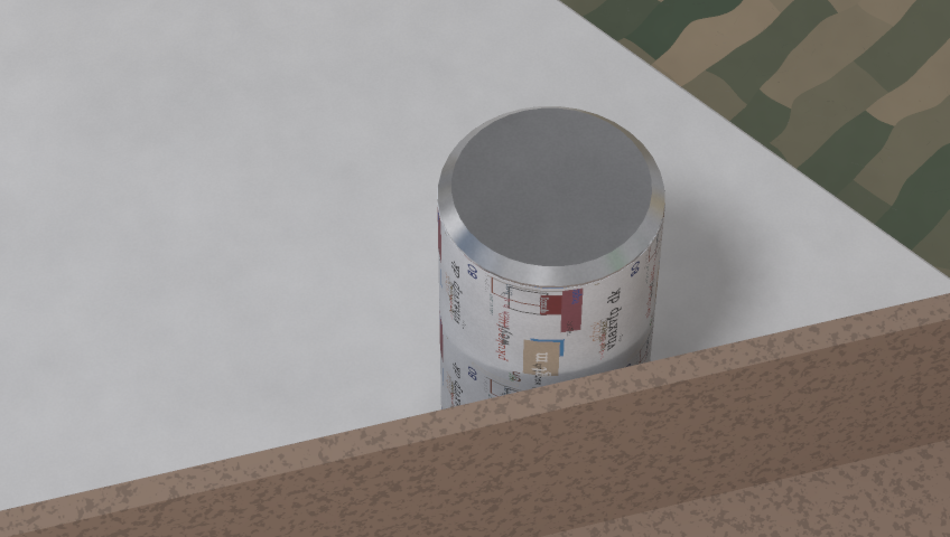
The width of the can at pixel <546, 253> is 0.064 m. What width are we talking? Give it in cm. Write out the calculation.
Actual size = 6.4 cm (given)
Answer: 6.4 cm
